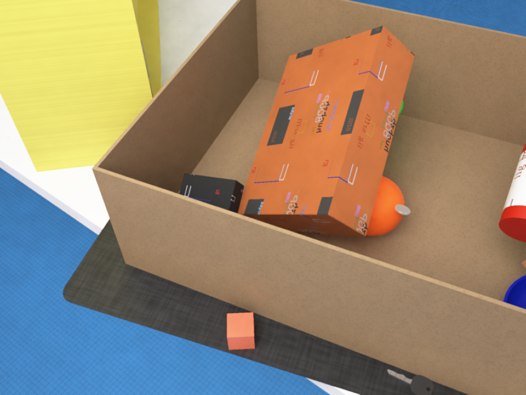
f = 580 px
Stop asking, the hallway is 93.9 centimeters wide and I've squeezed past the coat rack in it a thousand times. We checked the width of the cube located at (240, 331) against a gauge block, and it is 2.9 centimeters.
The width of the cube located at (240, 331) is 2.9 centimeters.
